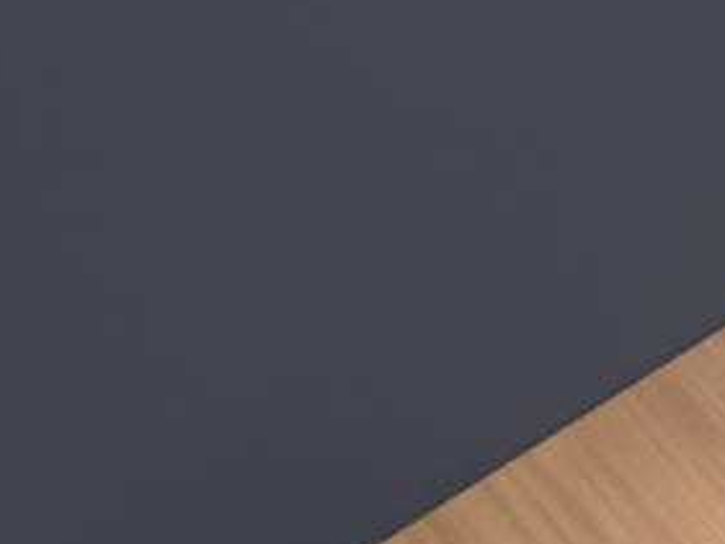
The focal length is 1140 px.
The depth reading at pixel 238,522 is 0.207 m.
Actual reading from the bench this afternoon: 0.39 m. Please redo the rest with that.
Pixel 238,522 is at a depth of 0.39 m.
